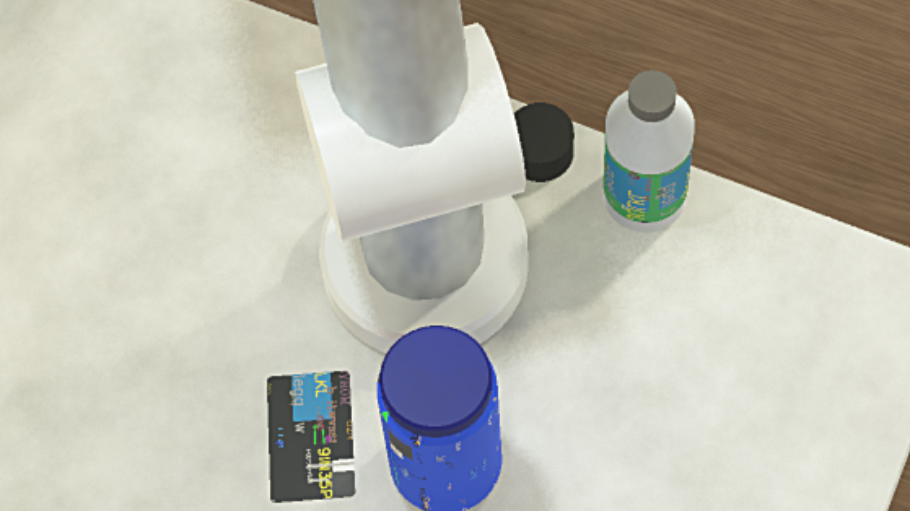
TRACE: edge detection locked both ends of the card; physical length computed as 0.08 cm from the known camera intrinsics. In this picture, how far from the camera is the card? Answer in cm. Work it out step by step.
0.08 cm can't be right, so I'll go by the picture.
True size: about 8.3 cm
Opposite edges: (307, 374), (313, 498)
Size in pixels = sqrt((313 - 307)^2 + (498 - 374)^2) = 124 px
Focal length: about 2420 px
Distance from the camera = focal length * true size / size in pixels = 2420 * 8.3 / 124 = 162.0 cm
